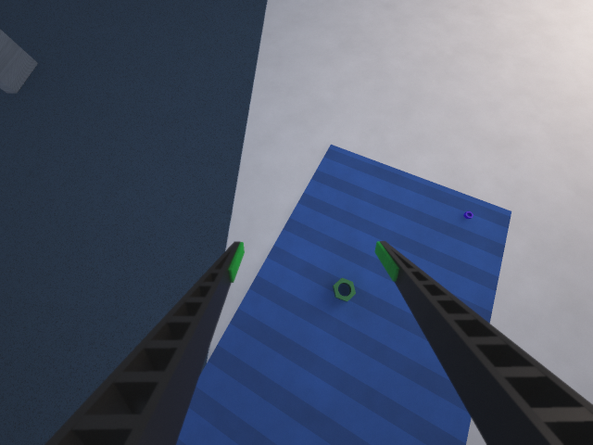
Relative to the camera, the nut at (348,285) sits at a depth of 282 mm.
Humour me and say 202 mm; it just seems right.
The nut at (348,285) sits 282 mm from the camera.
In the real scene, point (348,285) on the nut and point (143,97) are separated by 2092 mm, point to point.
